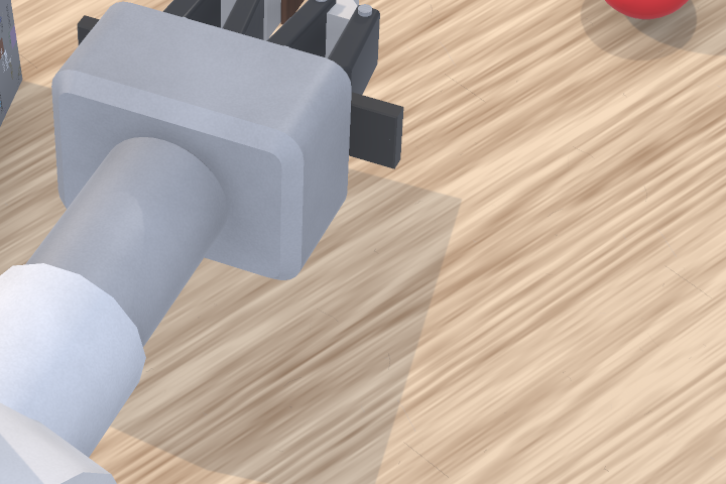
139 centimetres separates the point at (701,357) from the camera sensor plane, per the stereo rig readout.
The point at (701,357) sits 139 centimetres from the camera.
